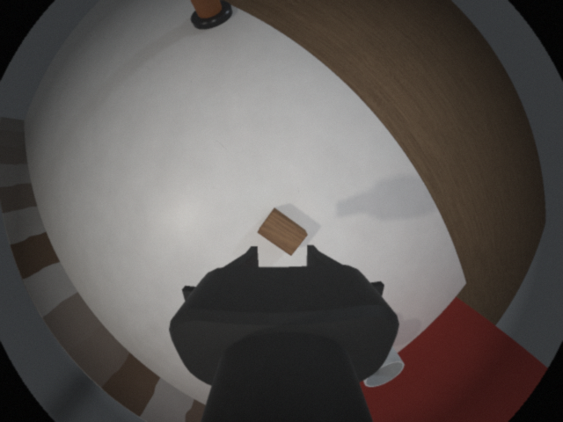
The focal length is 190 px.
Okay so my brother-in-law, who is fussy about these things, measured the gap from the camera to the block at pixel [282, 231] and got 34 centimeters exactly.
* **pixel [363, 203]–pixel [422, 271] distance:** 27 centimeters.
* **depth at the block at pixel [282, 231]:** 34 centimeters.
